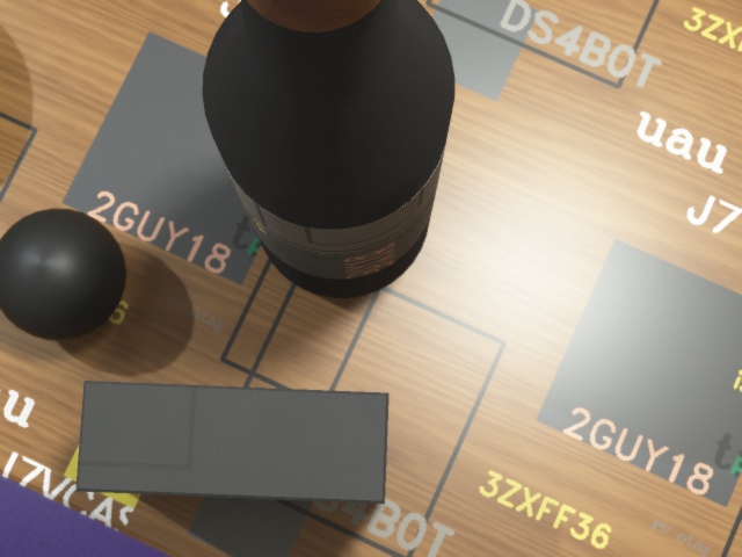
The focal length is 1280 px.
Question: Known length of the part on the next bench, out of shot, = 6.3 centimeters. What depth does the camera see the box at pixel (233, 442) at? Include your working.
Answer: True size ~ 8.5 cm
Edges: (80, 436), (386, 448)
Size in pixels = sqrt((386 - 80)**2 + (448 - 436)**2) = 306 px
Distance = focal length * true size / size in pixels = 1280 * 8.5 / 306 = 35.6 cm
